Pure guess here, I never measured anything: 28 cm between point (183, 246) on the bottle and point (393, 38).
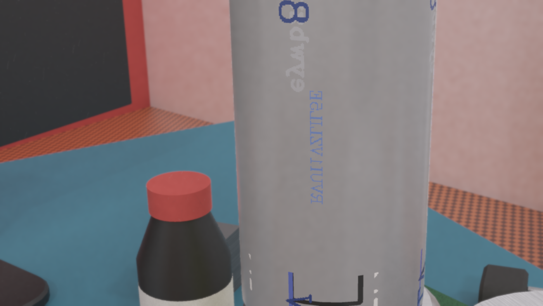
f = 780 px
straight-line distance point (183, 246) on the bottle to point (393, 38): 17 cm
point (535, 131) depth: 278.2 cm
